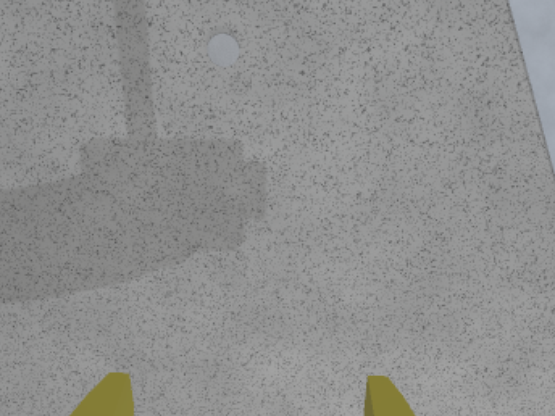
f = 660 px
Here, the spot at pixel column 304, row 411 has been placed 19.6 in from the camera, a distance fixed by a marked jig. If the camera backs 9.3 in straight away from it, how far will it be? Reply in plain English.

That comes to 28.9 in.

